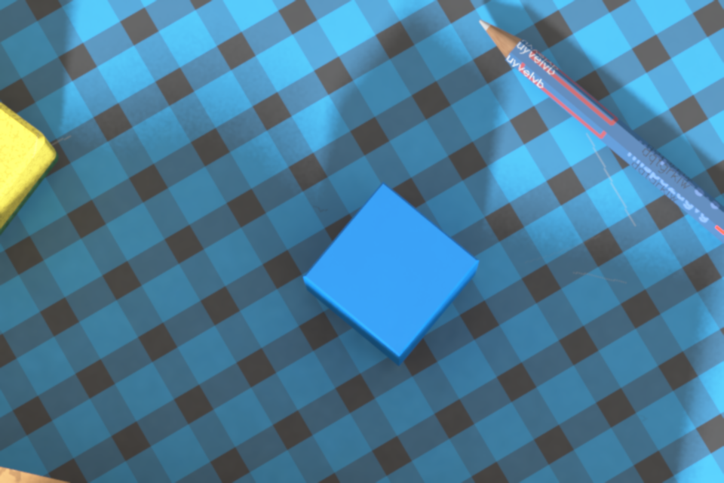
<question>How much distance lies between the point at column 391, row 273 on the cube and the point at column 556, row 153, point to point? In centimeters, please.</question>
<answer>8.2 centimetres</answer>
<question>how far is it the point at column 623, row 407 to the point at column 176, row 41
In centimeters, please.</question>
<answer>~19.4 centimetres</answer>
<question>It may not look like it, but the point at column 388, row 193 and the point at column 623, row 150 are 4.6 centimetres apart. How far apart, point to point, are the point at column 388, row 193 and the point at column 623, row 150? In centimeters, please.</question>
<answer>Based on your figure, 4.6 centimetres.</answer>
